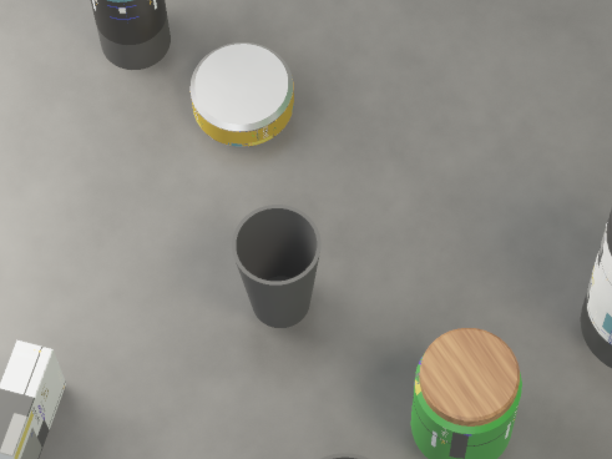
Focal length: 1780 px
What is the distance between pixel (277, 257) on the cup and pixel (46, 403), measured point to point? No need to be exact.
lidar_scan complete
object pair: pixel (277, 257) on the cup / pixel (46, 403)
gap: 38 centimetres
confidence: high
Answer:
According to the information above, 38 centimetres.
